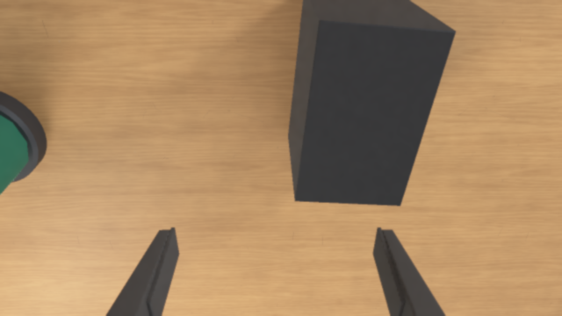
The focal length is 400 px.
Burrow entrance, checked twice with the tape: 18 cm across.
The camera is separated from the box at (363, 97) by 24.9 cm.
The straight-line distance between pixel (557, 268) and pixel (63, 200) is 57.4 cm.
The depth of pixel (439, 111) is 36.7 cm.
